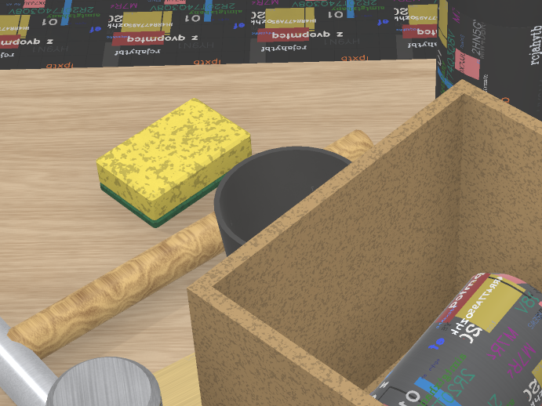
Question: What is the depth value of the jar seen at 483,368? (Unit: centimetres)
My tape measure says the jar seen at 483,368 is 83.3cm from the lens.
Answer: 83.3cm

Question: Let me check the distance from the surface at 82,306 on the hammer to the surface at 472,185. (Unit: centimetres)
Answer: approx. 27.1cm

